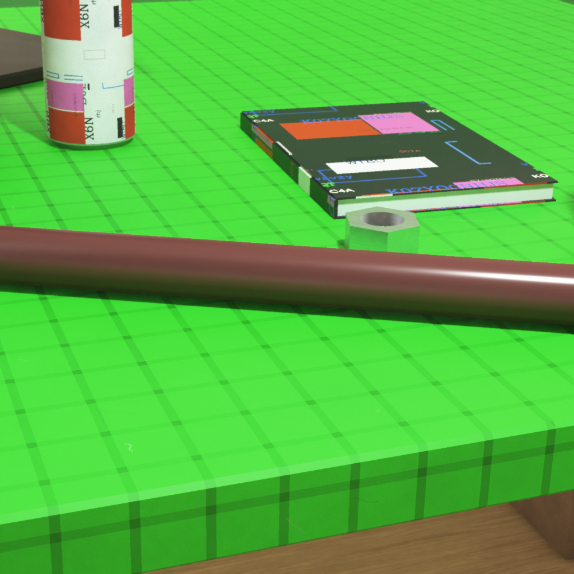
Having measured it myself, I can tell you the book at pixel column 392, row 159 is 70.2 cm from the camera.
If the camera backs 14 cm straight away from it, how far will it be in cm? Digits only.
84.2

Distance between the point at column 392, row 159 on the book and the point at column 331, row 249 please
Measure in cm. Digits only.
19.5

